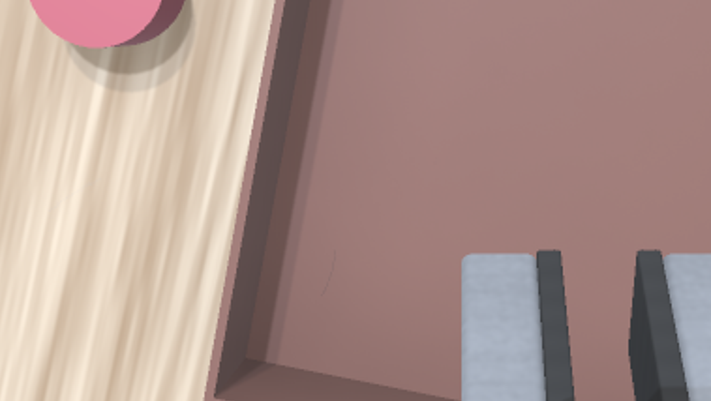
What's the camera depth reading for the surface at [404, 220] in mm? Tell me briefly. Close to 365 millimeters.
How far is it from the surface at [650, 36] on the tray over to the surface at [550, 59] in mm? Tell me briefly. 27 millimeters
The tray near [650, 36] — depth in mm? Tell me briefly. About 350 millimeters from the camera.
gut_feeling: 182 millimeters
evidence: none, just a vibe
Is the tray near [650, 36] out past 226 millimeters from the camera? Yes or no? yes
